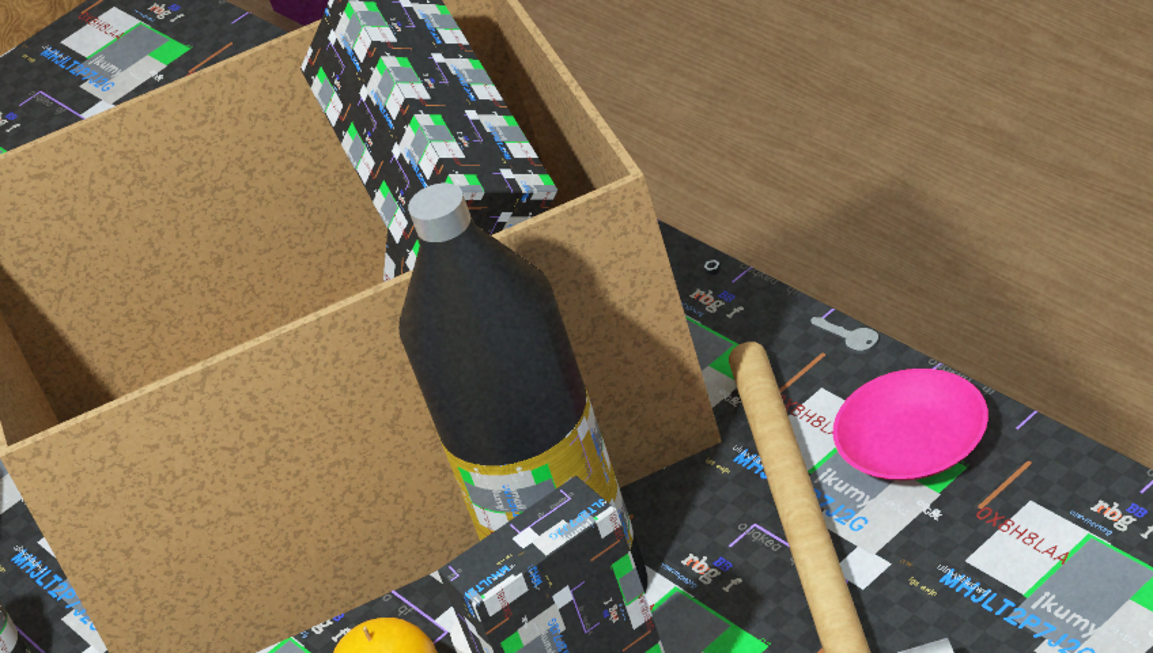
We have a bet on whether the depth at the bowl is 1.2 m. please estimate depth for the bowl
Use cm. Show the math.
Actual span ≈ 9.4 cm
Opposite edges: (834, 424), (986, 424)
Apparent span = 986 − 834 = 152 px
Focal length ≈ 2470 px
Depth = focal length × actual span ÷ apparent span = 2470 × 9.4 ÷ 152 = 152.8 cm
